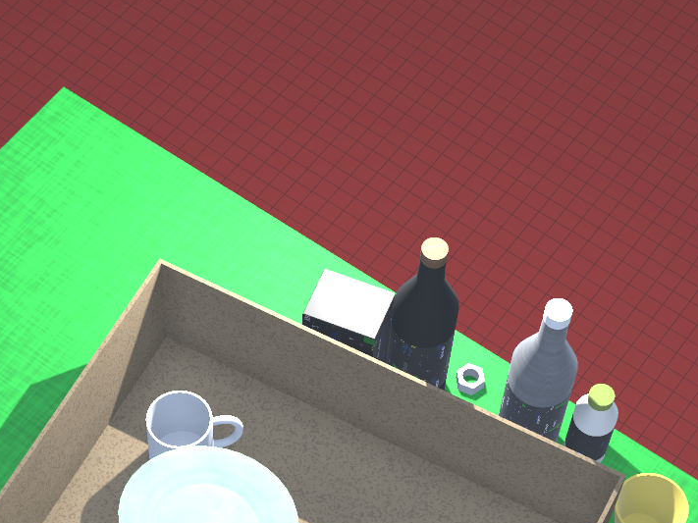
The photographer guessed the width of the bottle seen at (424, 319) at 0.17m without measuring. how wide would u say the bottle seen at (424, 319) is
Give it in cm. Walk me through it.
Distance ≈ 224.2 cm
Edges: (394, 305), (456, 316)
Span in pixels = √((456 − 394)² + (316 − 305)²) = 63 px
Focal length ≈ 1950 px
True span = distance × span in pixels / focal length = 224.2 × 63 / 1950 = 7.2 cm
